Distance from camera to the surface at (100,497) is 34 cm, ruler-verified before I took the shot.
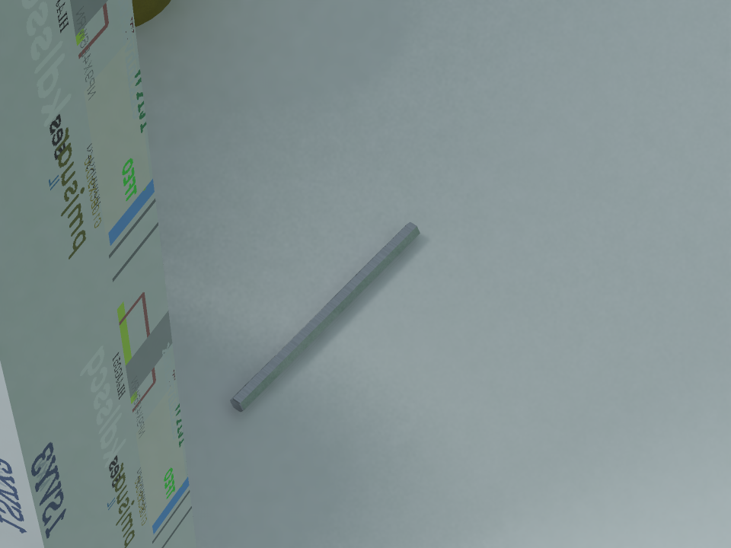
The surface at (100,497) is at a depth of 34 cm.
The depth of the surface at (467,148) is 49 cm.
